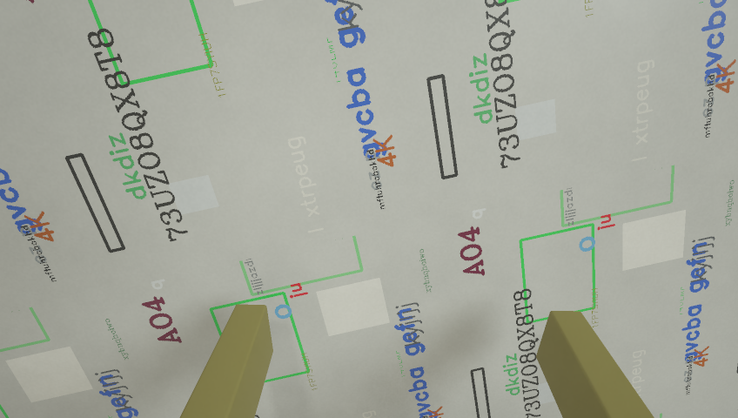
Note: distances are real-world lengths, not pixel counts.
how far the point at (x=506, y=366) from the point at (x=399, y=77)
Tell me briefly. roughly 0.099 m
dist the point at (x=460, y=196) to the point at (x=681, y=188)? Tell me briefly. About 0.066 m, straight-line.
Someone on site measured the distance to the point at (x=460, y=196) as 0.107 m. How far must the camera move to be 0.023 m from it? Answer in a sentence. That would be 0.084 m.
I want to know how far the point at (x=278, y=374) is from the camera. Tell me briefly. 0.121 m from the camera.
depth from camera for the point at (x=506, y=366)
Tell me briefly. 0.126 m from the camera.
